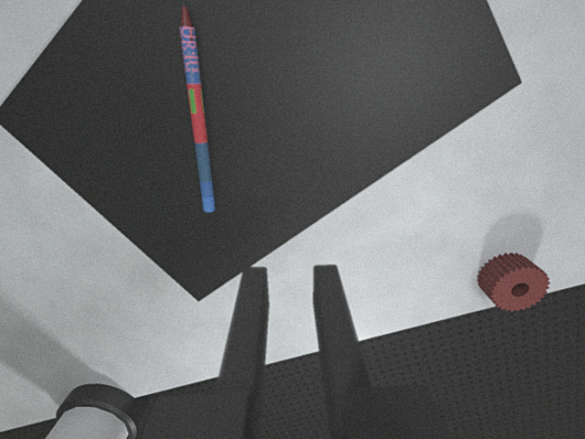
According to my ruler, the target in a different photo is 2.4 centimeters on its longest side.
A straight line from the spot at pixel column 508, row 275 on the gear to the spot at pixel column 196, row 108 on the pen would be 26.2 centimeters long.
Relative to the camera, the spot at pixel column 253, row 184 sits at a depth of 22.5 centimeters.
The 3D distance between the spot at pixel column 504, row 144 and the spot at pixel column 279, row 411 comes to 154.4 centimeters.
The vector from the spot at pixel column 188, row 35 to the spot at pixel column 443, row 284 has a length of 27.3 centimeters.
